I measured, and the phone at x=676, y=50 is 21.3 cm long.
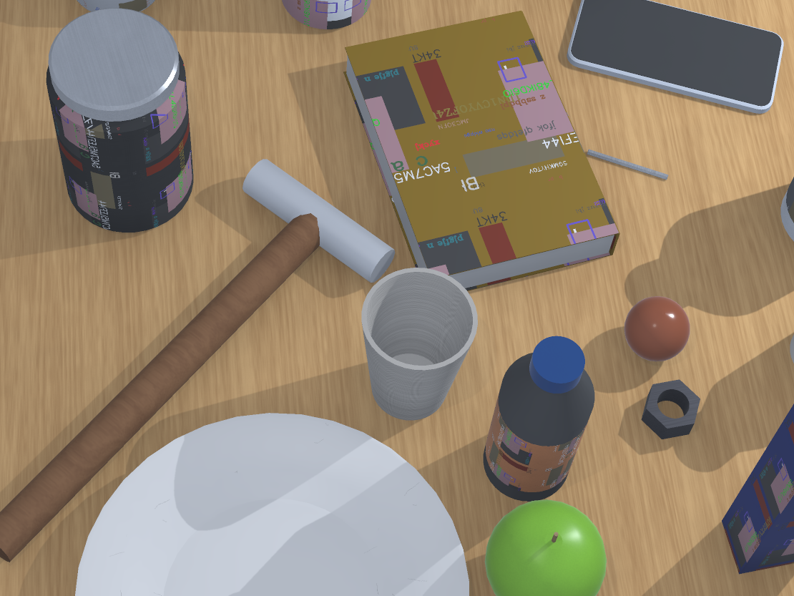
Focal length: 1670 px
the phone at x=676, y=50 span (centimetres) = 21.3
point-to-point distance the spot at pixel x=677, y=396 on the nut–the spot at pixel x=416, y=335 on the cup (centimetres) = 24.3
